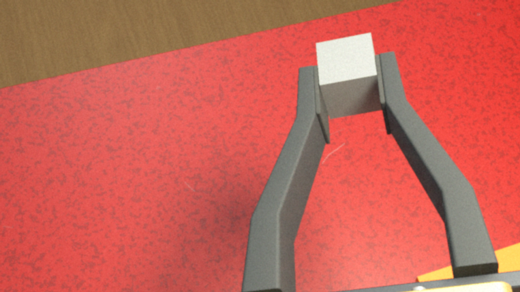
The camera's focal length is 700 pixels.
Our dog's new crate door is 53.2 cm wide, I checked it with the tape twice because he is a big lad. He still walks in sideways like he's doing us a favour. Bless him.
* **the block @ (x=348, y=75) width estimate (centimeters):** 2.4
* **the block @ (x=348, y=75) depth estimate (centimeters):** 29
